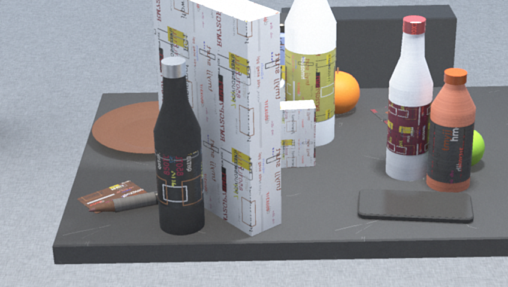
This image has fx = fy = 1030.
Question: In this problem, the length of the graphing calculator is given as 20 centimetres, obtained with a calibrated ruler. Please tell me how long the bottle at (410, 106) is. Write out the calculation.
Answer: Depth ≈ 142.4 cm
Endpoints: (405, 180), (415, 16)
Size in pixels = √((415 − 405)² + (180 − 16)²) = 164 px
Physical size = depth × size in pixels / focal length = 142.4 × 164 / 1030 = 22.7 cm
